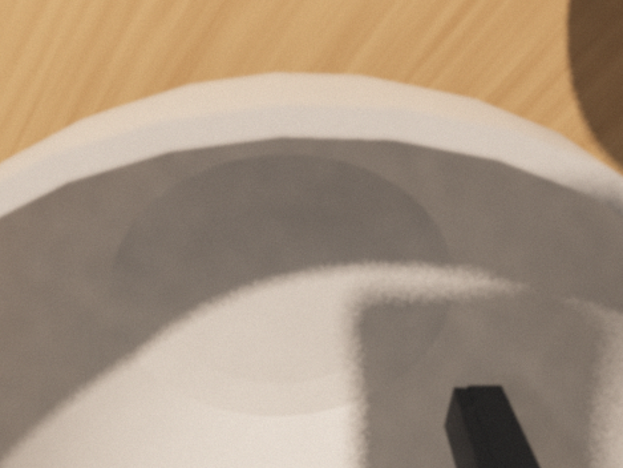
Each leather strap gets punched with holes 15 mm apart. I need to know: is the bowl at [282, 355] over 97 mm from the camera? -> Yes.
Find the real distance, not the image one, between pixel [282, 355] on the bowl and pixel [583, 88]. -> Approximately 74 mm.
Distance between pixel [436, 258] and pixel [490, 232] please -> Approximately 13 mm.
